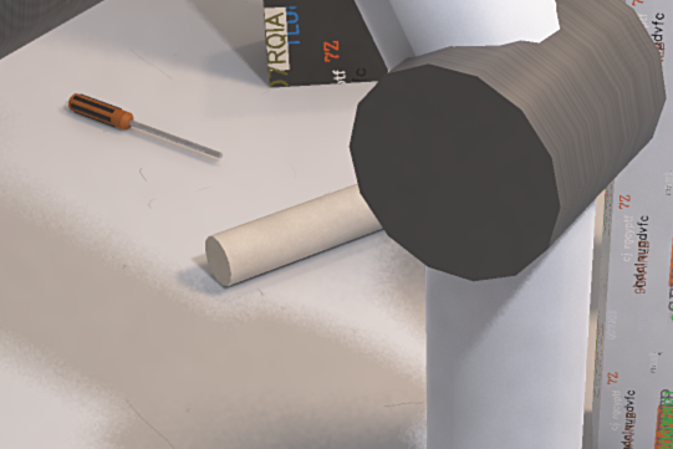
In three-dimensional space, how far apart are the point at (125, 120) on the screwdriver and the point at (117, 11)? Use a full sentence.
The vector from the point at (125, 120) on the screwdriver to the point at (117, 11) has a length of 16.1 cm.

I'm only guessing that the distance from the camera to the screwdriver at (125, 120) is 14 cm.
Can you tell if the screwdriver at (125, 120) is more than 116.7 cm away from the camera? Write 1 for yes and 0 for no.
0

